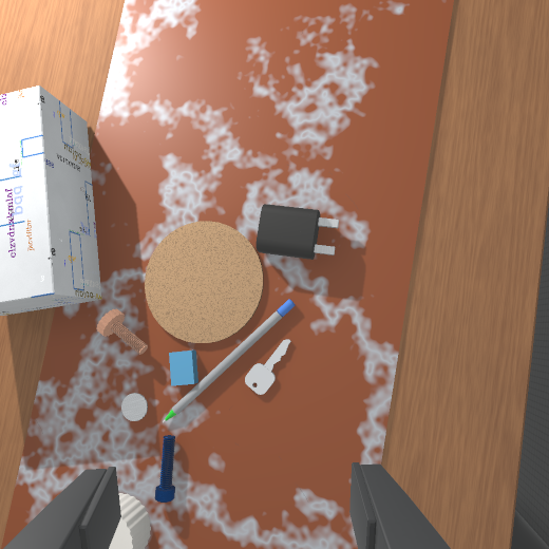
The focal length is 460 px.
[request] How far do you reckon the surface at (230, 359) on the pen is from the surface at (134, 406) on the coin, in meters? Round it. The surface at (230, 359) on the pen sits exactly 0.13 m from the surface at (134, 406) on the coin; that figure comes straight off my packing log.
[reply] 0.13 m
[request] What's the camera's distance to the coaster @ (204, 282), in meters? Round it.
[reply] Around 0.53 m
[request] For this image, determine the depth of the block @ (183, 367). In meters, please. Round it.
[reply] Around 0.52 m
